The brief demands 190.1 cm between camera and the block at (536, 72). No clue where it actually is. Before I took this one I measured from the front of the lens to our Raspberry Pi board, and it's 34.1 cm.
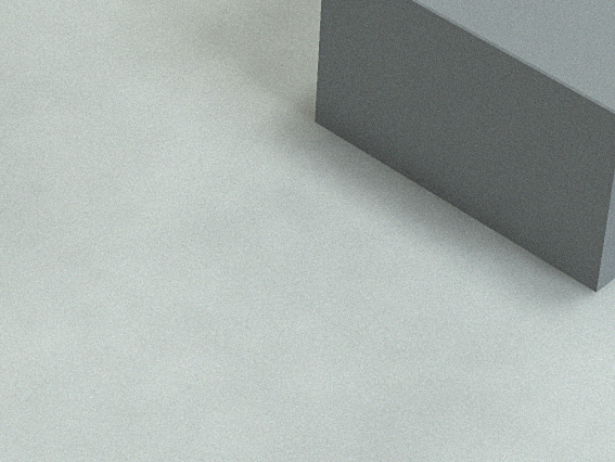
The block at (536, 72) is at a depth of 54.2 cm.
